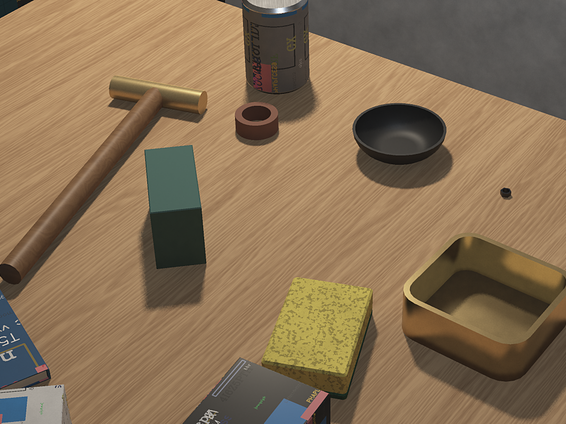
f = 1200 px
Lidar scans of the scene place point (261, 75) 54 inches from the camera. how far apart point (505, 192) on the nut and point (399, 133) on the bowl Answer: 5.9 inches.
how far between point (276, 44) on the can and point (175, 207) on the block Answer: 12.2 inches.
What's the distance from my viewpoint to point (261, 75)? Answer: 54 inches.
